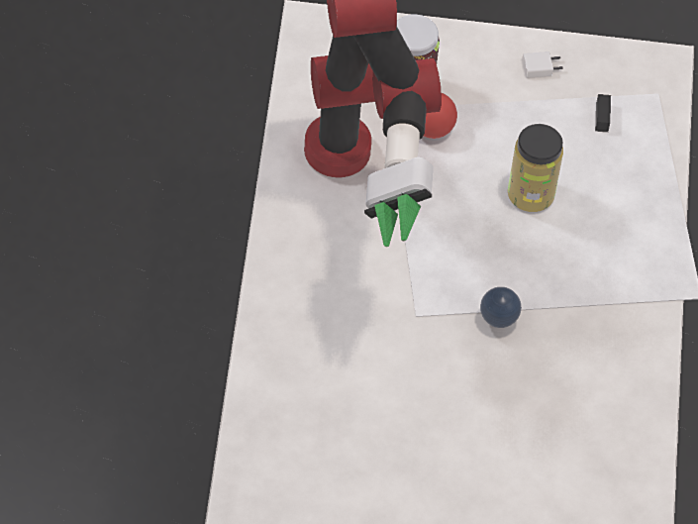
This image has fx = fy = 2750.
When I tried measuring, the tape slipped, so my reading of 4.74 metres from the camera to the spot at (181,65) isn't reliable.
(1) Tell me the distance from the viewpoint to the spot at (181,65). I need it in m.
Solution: 4.84
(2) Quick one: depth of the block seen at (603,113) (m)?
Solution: 3.98
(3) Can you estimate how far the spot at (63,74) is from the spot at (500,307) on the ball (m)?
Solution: 1.33
